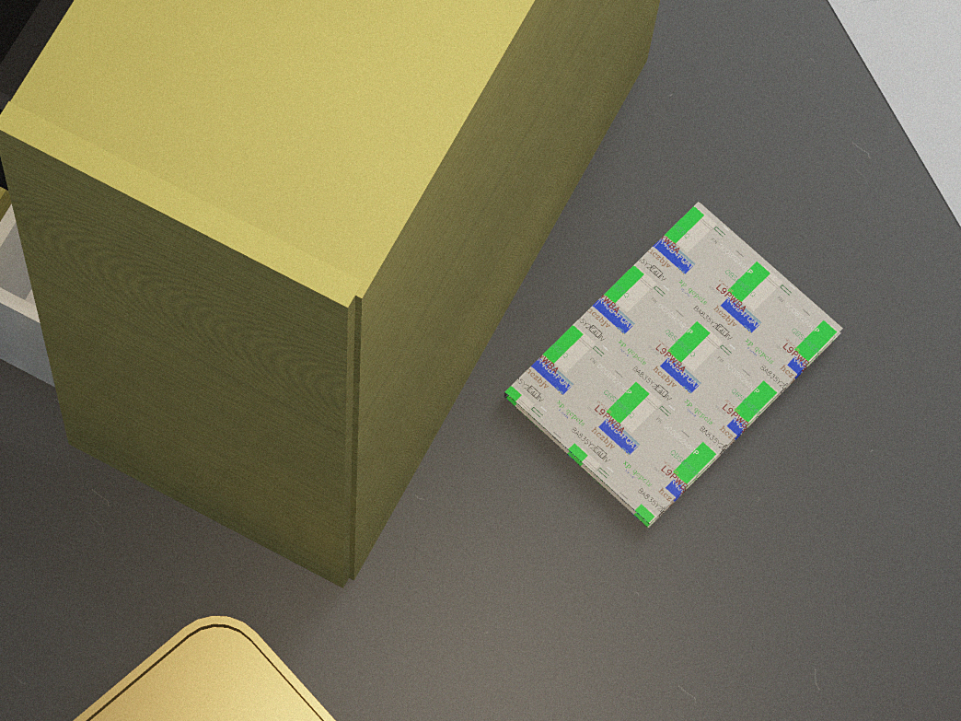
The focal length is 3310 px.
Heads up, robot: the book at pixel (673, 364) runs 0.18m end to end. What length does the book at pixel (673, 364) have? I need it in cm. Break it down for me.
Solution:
True size = 18.0 cm (as stated)
No estimate is needed, so the answer is 18.0 cm.
